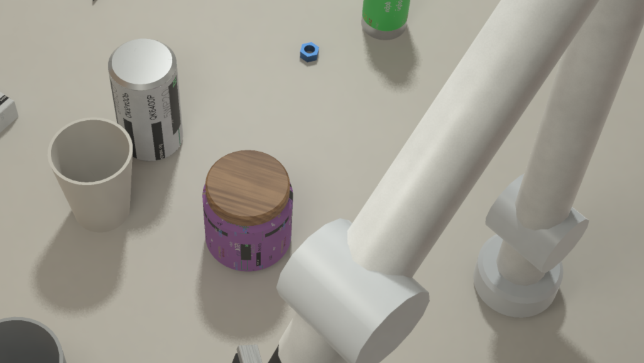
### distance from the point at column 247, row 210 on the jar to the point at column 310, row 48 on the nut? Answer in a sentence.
It comes to 298mm.

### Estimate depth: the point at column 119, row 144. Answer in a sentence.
It's roughly 1079mm from the lens.

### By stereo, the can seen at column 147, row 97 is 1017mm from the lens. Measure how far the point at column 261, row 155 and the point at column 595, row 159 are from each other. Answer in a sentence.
I get 350mm.

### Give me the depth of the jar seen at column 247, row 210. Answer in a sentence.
It's 966mm away.

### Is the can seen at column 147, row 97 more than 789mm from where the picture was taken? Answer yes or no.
Yes

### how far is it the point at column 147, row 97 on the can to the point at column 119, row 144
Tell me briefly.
50mm

